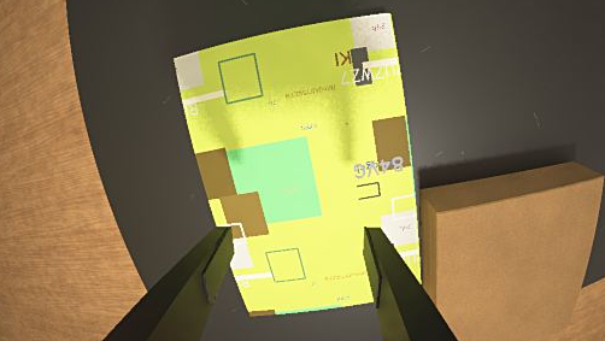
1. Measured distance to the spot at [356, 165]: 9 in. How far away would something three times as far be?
That would be 27 in.
